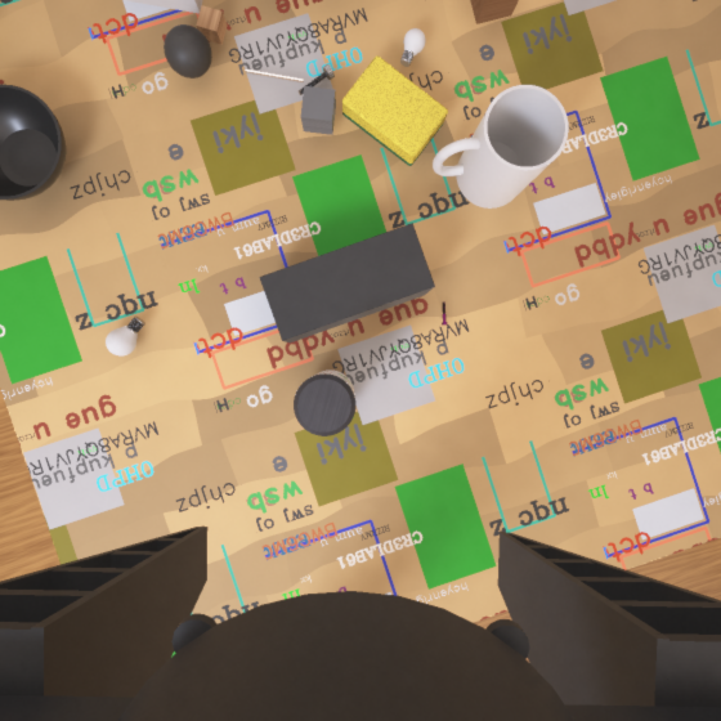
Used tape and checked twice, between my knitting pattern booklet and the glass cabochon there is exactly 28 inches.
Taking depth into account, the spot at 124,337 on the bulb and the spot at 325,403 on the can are 10 inches apart.
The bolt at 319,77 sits 21 inches from the camera.
